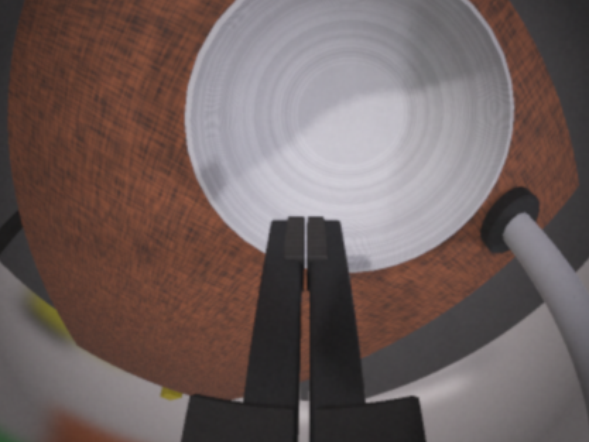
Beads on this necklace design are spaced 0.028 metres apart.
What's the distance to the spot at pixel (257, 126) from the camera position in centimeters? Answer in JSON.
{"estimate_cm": 15.5}
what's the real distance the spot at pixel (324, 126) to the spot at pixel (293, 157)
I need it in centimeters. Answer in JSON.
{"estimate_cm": 3.3}
